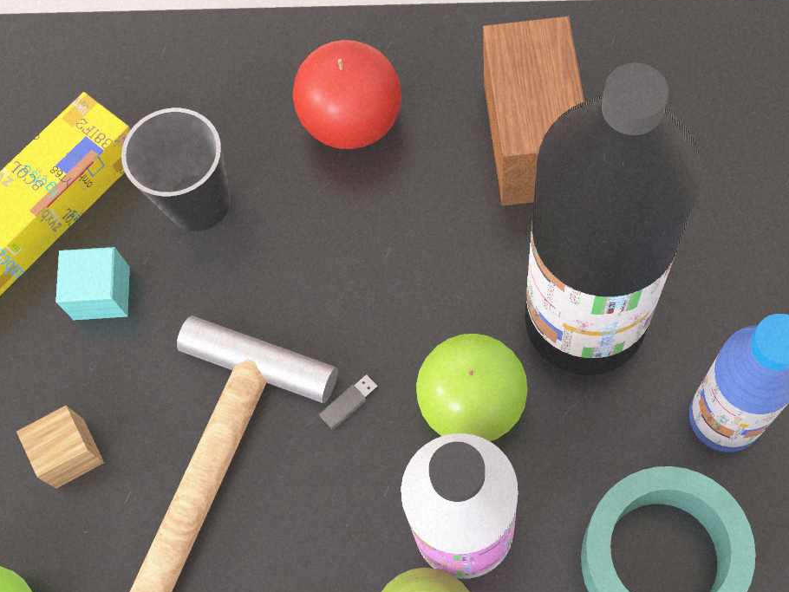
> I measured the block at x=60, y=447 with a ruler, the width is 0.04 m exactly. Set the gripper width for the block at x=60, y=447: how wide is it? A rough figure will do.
0.04 m
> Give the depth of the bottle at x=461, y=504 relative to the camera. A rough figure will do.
0.61 m
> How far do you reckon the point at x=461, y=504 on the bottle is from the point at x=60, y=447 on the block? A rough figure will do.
0.29 m
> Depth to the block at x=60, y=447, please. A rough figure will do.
0.75 m
